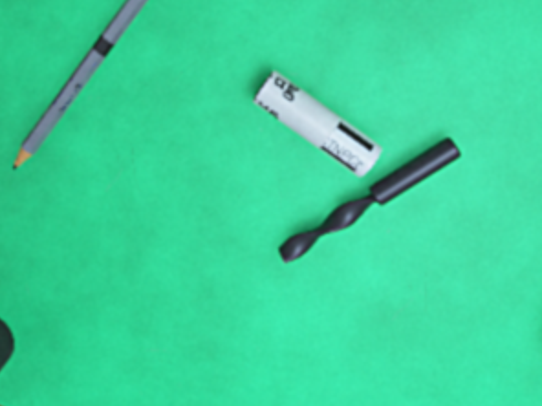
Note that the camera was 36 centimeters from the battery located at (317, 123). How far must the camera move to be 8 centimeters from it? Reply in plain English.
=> Going by the figure you gave, it's 28 centimeters.
